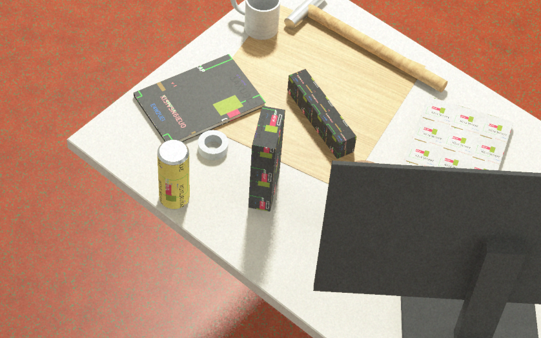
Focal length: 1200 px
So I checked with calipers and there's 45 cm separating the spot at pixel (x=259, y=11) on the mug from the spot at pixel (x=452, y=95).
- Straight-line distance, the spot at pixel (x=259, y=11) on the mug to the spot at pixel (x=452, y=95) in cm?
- 45 cm, as you mentioned.
